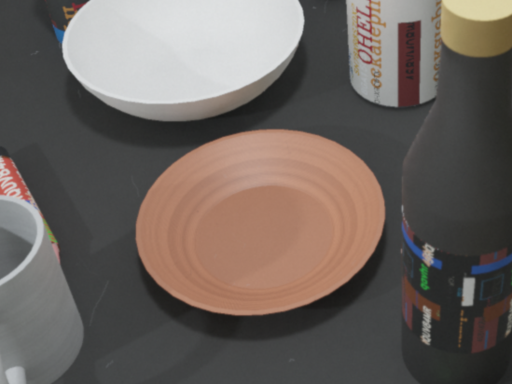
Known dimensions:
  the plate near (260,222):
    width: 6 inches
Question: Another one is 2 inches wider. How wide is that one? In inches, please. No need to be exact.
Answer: 8 inches

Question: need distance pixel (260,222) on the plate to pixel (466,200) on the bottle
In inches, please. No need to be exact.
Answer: 9 inches

